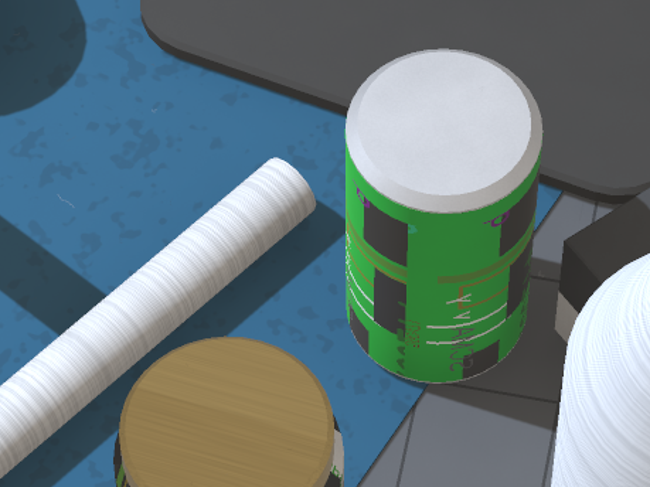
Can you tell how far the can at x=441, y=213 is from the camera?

105 cm

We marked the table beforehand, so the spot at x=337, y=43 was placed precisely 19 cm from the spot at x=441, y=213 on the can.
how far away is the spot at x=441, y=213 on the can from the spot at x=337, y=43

19 cm

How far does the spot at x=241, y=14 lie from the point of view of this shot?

127 cm

